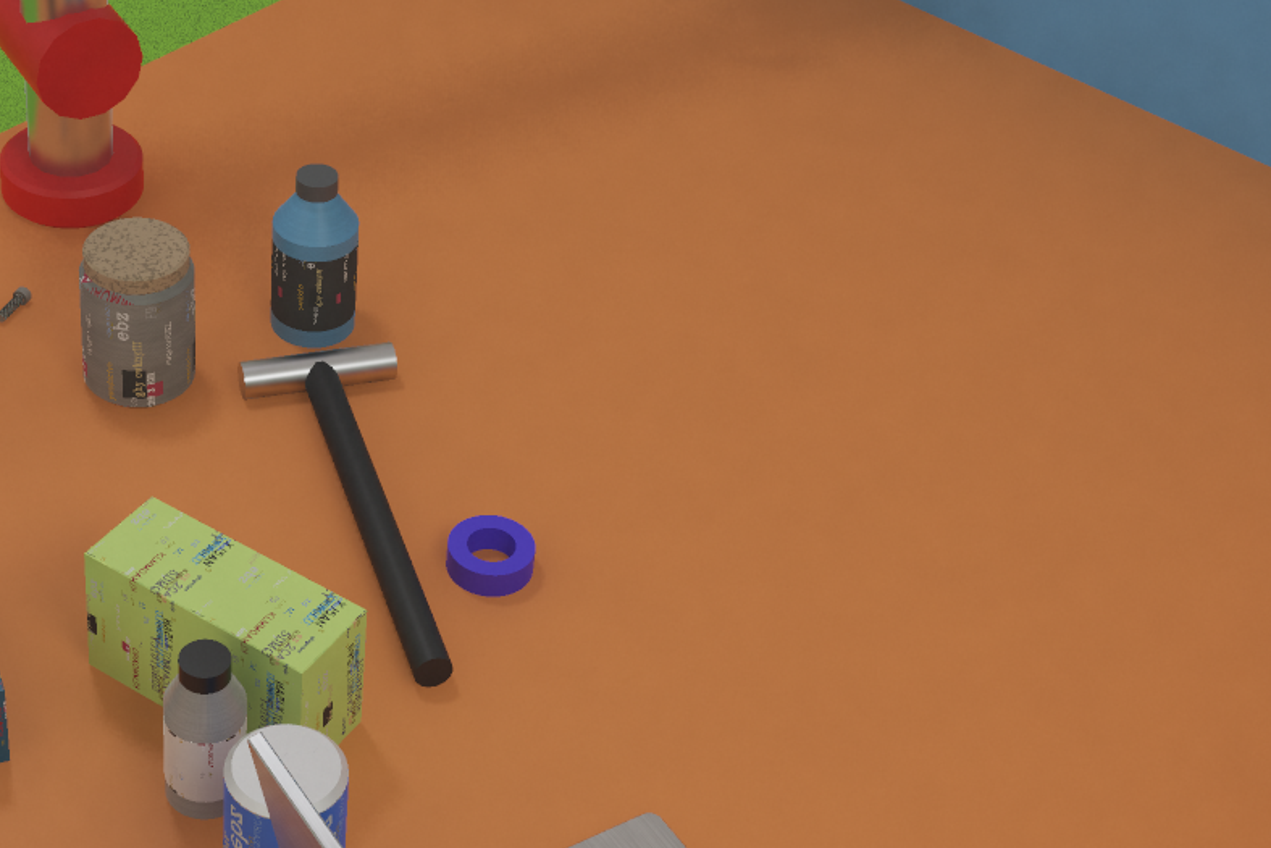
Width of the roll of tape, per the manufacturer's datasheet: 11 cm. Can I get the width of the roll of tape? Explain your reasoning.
Actual size = 11.0 cm (from the question)
Answer: 11.0 cm
